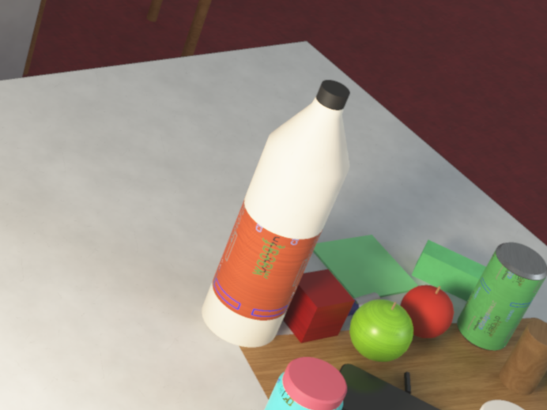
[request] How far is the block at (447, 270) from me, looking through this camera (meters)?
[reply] 1.57
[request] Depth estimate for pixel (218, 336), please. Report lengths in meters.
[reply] 1.38
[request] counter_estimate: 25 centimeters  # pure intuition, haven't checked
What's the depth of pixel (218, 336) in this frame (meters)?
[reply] 1.38
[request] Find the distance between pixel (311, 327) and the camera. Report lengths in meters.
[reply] 1.41
